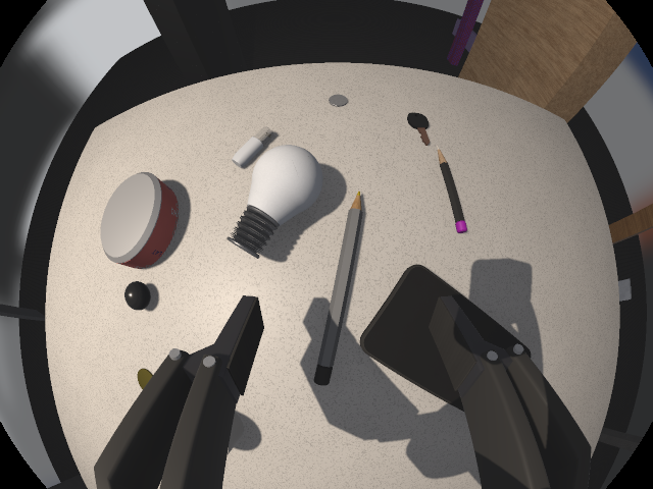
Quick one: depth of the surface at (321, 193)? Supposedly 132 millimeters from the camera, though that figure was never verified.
178 millimeters

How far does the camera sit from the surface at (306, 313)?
155 millimeters

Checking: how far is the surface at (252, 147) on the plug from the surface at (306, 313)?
142 millimeters

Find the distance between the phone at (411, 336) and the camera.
140 millimeters

